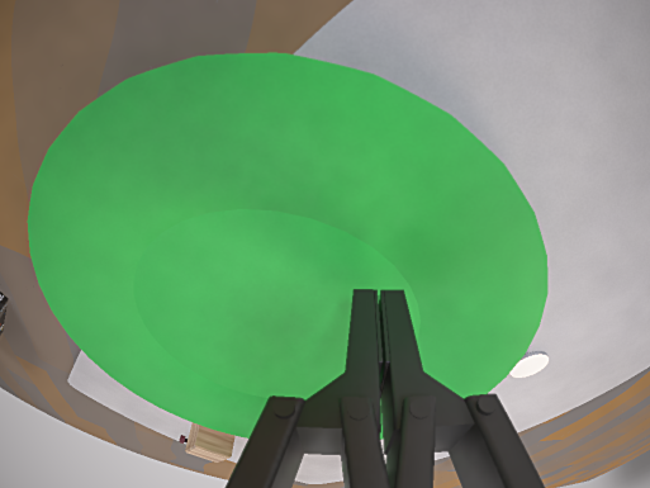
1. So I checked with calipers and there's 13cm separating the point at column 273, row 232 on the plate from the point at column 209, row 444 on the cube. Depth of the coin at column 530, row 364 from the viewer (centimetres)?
11 cm.
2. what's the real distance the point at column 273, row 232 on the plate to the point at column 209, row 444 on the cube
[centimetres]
13 cm.
